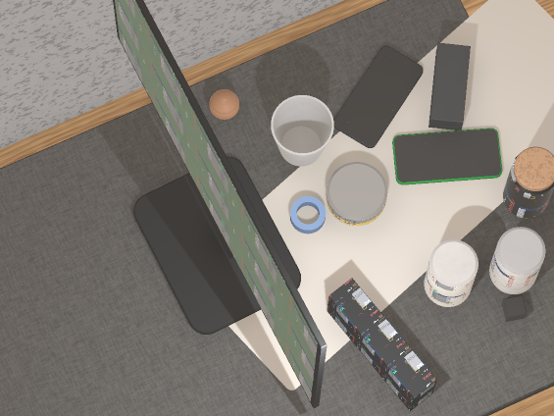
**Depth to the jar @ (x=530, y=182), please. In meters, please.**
3.75 m.

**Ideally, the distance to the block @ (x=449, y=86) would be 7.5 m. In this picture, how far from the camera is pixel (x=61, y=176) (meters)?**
3.89 m.

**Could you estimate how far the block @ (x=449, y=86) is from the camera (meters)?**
3.89 m.

